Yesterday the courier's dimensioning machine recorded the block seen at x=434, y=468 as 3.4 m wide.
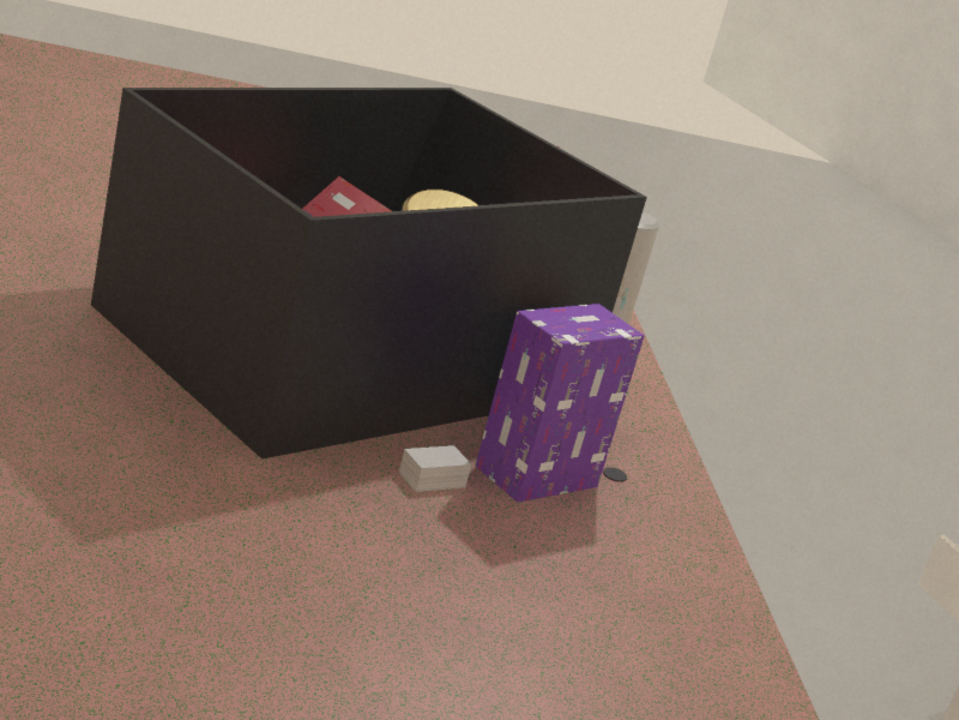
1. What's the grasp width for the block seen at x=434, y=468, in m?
About 0.04 m, going by the photo. Is 3.4 m a typo?
